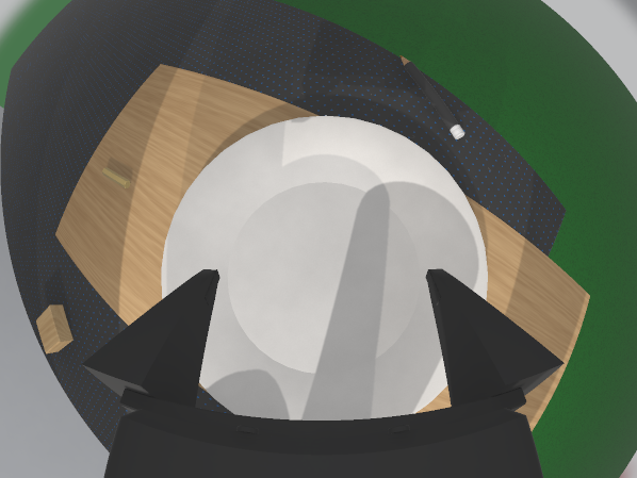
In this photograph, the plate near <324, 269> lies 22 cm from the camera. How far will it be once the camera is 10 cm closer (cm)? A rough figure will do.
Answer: 12 cm
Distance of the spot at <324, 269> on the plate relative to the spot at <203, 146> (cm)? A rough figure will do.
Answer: 18 cm
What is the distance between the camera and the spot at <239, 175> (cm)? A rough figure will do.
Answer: 23 cm
